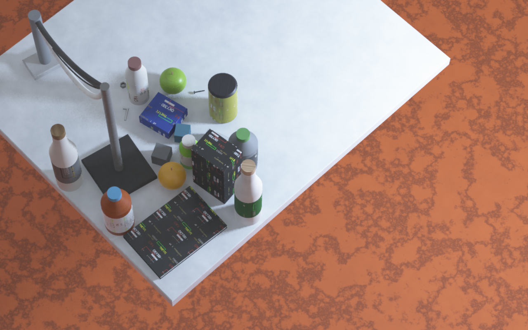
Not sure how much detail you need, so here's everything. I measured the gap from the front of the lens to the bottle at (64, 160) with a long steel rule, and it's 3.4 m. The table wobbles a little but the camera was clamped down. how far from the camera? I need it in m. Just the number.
3.4

